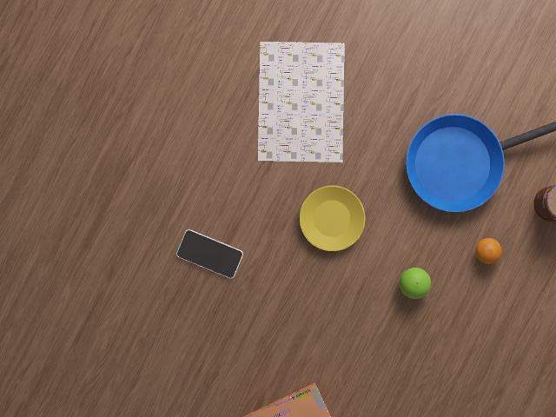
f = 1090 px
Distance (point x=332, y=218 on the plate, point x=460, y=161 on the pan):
1.1 ft
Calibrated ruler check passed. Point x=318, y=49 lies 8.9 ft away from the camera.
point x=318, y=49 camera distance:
8.9 ft
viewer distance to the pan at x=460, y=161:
8.9 ft
